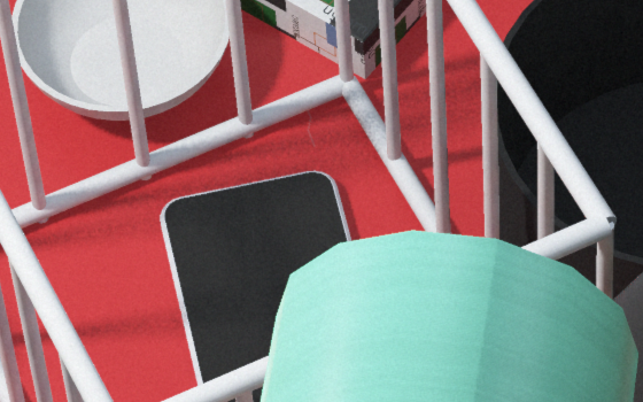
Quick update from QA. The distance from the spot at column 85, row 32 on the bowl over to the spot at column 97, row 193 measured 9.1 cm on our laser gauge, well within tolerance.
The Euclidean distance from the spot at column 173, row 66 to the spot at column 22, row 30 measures 6.9 cm.
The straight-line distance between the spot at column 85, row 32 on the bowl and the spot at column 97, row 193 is 9.1 cm.
